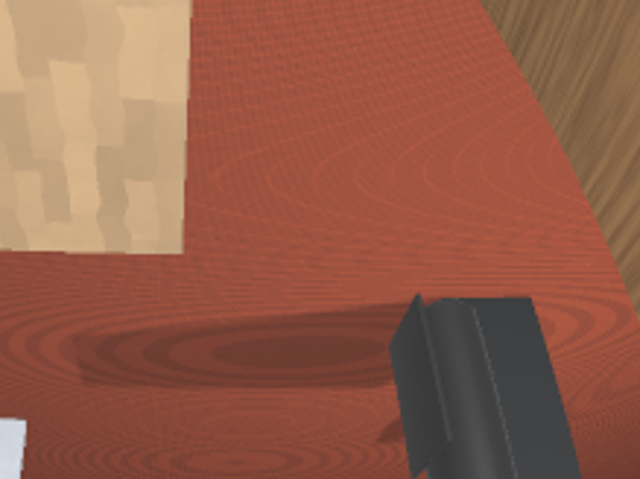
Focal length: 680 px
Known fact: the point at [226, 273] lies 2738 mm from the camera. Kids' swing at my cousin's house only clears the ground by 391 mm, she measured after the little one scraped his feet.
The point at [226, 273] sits 2738 mm from the camera.
